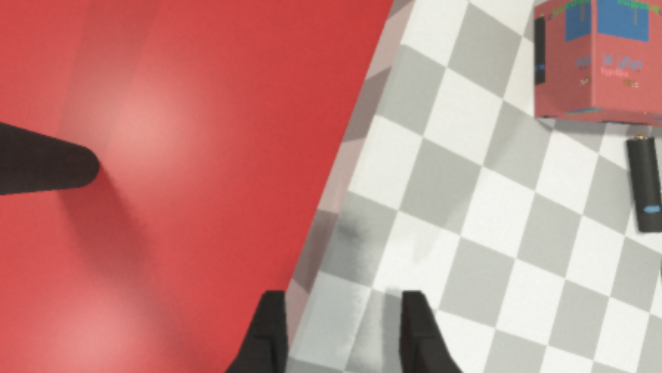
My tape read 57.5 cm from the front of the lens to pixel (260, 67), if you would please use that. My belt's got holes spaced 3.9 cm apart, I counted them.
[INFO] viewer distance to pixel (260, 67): 57.5 cm.
